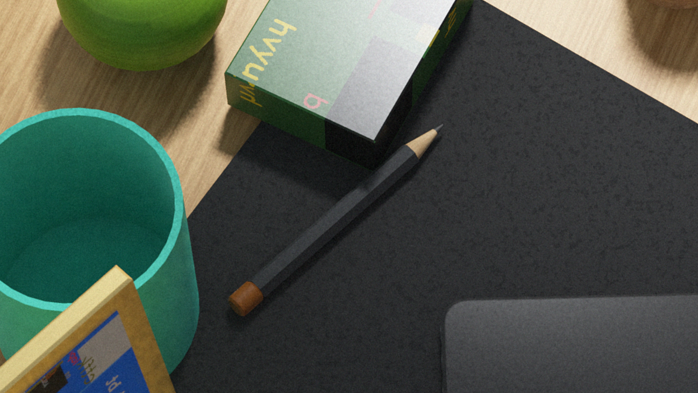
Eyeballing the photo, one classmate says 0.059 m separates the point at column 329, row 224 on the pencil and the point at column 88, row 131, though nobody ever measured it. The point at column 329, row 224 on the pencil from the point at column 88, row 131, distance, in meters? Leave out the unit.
0.115
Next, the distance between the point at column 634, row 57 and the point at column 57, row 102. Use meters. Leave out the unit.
0.239
